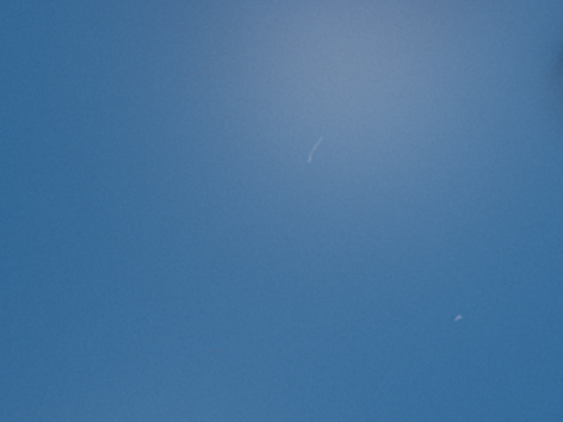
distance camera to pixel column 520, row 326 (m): 0.2
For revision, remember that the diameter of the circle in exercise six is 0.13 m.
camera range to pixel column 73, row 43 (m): 0.18
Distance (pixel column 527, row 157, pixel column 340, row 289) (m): 0.06
